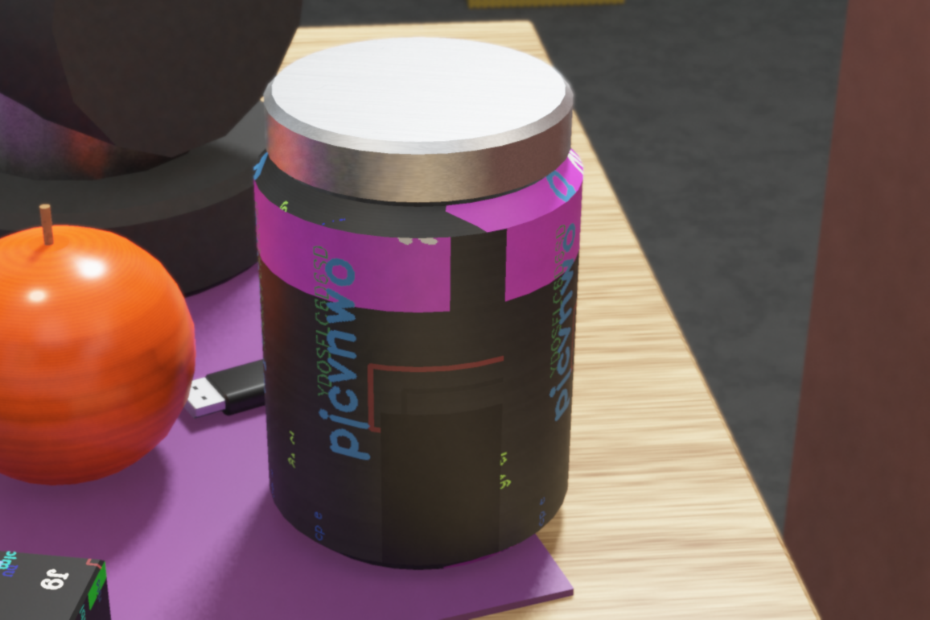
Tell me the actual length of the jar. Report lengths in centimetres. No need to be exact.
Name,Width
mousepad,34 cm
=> Roughly 13 cm.
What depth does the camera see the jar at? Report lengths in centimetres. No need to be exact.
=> Roughly 35 cm.
